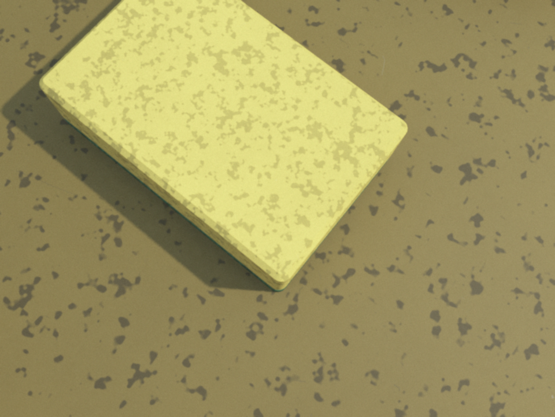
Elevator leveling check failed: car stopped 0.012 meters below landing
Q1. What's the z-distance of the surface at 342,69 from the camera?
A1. 0.238 meters.

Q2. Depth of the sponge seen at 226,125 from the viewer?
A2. Estimated at 0.194 meters.

